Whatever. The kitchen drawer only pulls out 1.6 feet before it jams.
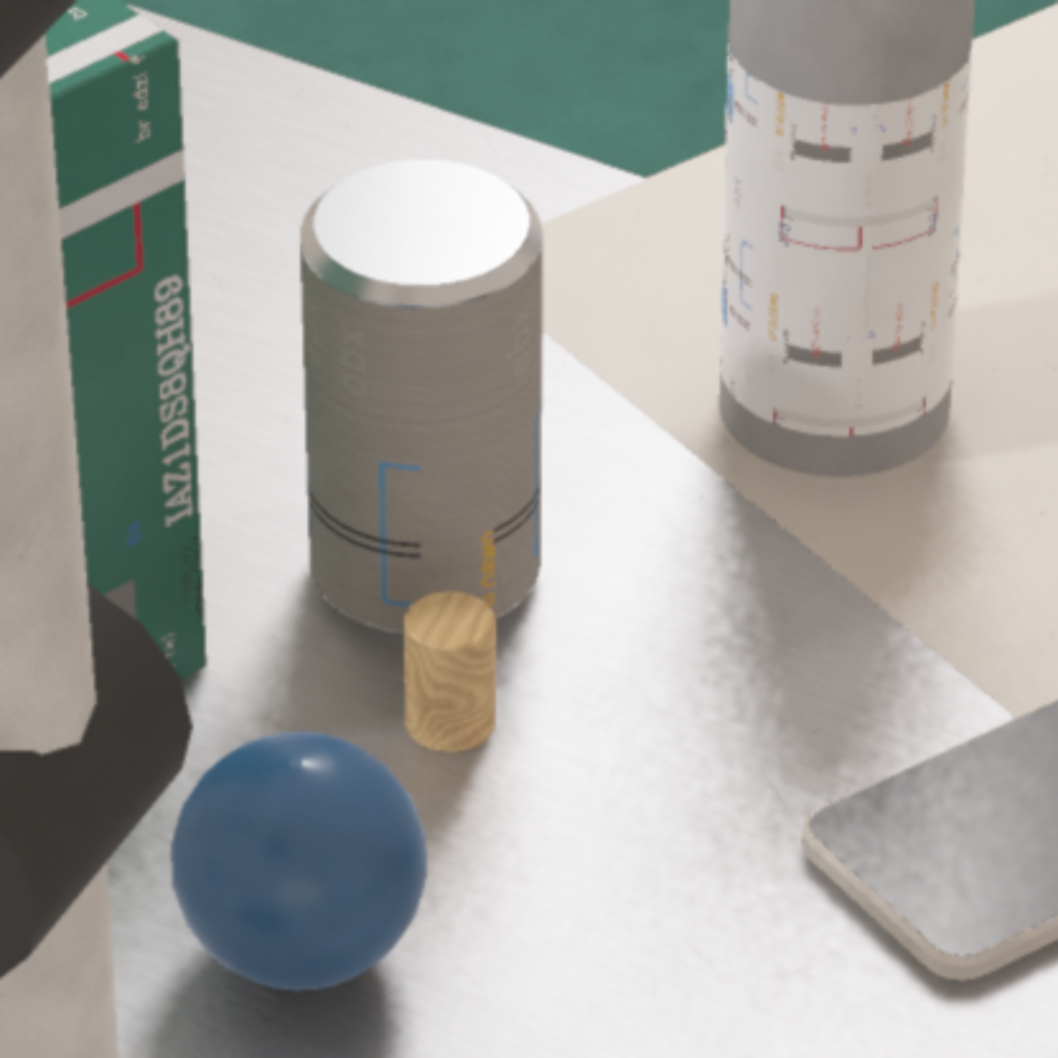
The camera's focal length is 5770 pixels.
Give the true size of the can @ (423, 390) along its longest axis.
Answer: About 0.4 feet.
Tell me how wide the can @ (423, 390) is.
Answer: Around 0.2 feet, I'd say.
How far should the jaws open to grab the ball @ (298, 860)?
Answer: About 0.2 feet across.
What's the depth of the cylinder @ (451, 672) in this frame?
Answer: Estimated at 5.1 feet.
